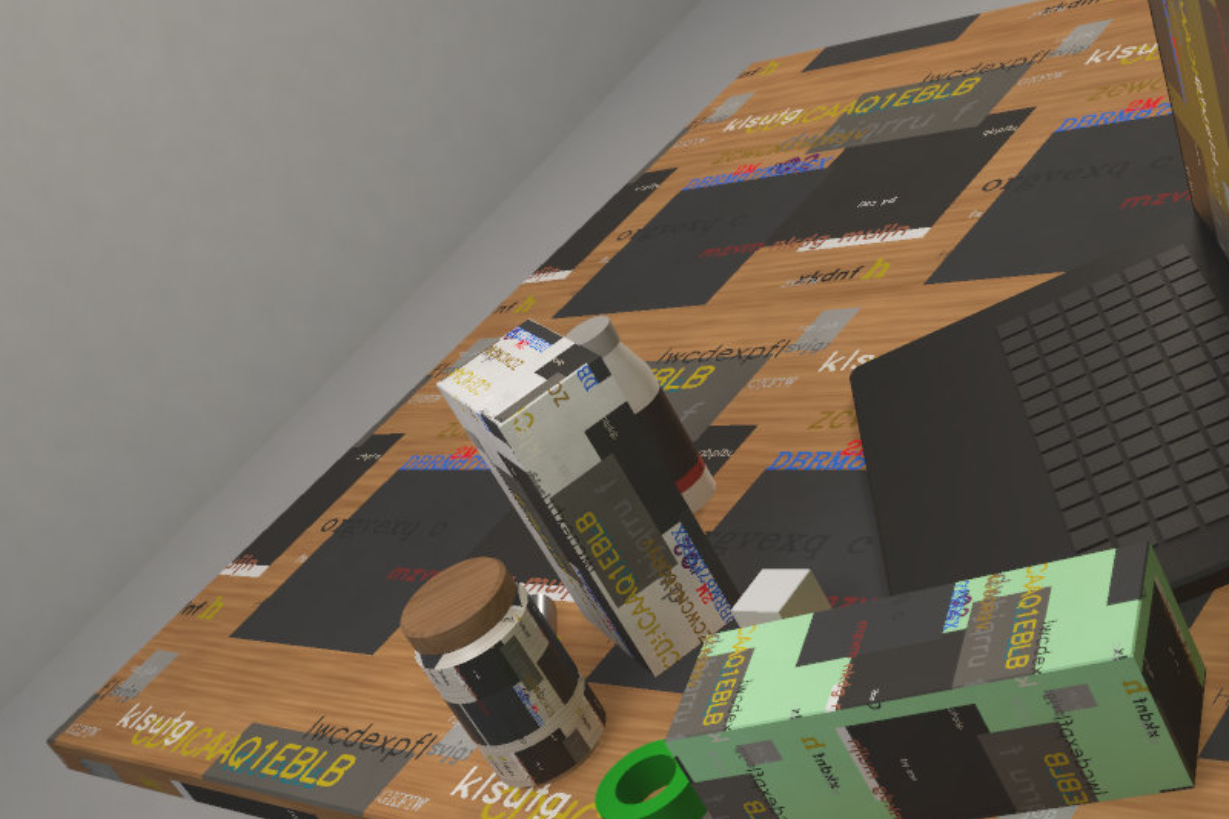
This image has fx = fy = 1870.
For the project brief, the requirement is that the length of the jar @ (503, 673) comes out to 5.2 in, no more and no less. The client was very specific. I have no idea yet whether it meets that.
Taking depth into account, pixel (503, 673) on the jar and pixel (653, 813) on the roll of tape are 4.3 in apart.
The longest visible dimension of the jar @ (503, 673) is 4.6 in.
